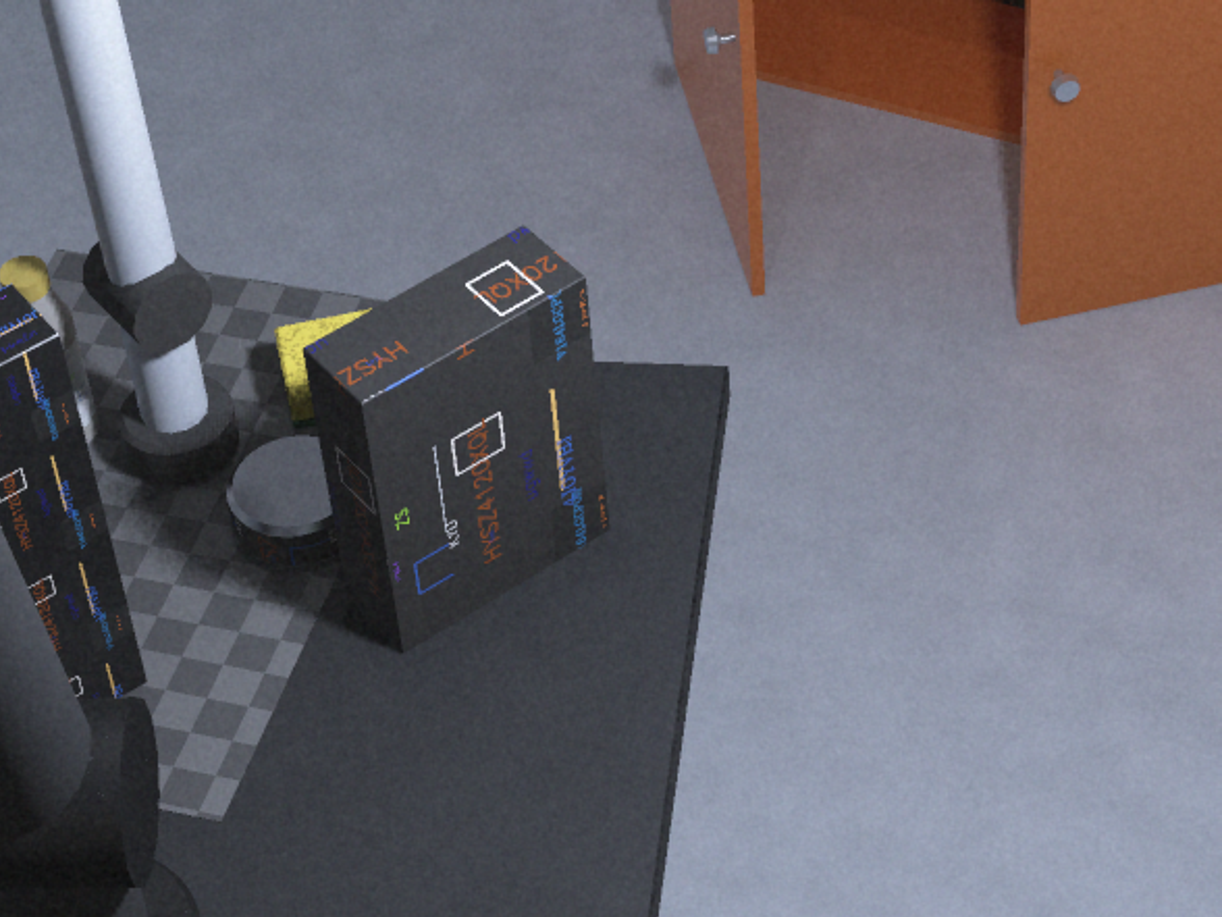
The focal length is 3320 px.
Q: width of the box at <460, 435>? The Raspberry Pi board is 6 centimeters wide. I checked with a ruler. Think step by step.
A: Depth ≈ 191.5 cm
Endpoints: (334, 510), (593, 366)
Size in the image = √((593 - 334)² + (510 - 366)²) = 296 px
Real size = depth × size in the image / focal length = 191.5 × 296 / 3320 = 17.1 cm
